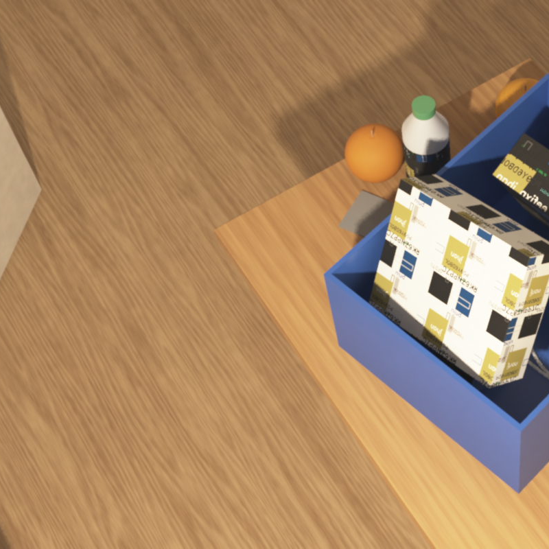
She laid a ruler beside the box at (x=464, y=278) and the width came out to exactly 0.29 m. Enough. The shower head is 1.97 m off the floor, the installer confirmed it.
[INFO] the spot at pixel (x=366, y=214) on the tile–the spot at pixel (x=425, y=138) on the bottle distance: 0.2 m
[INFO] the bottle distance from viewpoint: 2.28 m
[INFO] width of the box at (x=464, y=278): 0.29 m
